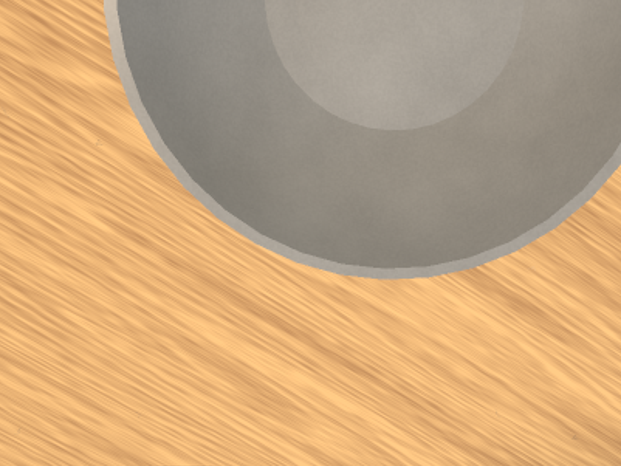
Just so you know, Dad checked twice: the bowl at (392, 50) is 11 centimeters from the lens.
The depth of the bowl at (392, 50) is 11 centimeters.
